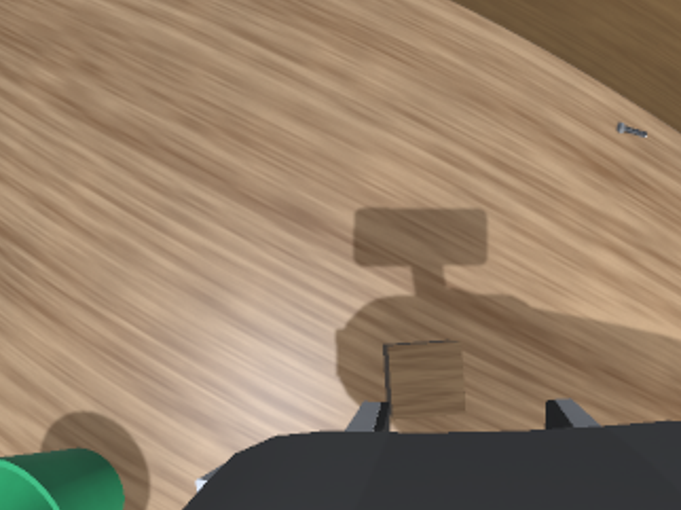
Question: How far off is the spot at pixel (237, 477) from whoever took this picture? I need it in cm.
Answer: 6.2 cm.

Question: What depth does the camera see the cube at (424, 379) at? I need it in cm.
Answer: 23.8 cm.

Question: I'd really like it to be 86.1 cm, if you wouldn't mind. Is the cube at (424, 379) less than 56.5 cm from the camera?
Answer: Yes.

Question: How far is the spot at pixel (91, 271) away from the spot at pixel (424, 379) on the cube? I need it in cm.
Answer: 18.6 cm.

